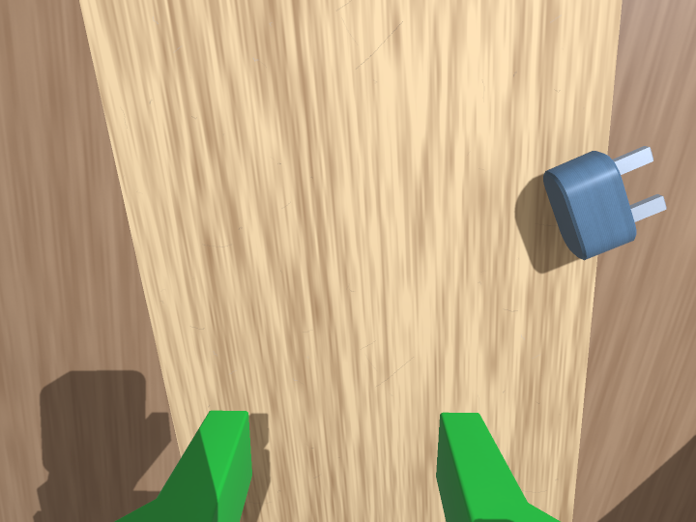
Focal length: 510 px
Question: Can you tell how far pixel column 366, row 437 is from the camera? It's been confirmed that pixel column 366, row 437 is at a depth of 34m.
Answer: Roughly 0.275m. The 34m figure must have the wrong number or unit.

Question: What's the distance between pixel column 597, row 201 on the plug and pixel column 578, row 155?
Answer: Somewhere around 0.03m.

